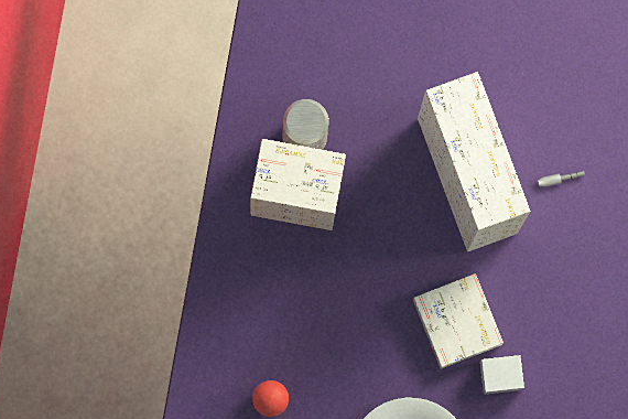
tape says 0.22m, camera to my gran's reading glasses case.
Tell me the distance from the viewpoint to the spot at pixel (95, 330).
~5.23m
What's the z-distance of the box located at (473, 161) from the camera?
~4.14m
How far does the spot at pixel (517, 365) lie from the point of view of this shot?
~4.29m
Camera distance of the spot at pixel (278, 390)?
~4.28m
